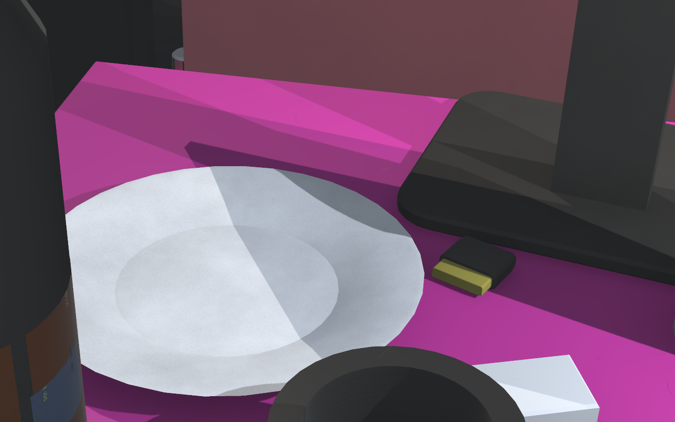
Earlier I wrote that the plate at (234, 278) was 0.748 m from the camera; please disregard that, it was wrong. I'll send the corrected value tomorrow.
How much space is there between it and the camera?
Close to 0.633 m.
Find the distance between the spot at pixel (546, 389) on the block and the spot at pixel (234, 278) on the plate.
I'd say 0.179 m.
